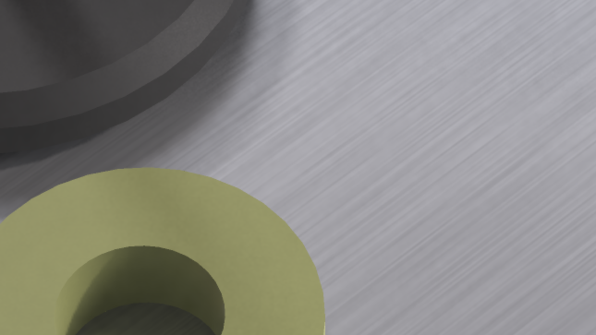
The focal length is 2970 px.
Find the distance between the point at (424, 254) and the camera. The camera is 59 centimetres from the point at (424, 254).
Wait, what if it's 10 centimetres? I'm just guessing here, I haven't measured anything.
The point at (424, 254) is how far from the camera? 59 centimetres.
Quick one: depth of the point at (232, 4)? It's roughly 61 centimetres from the lens.
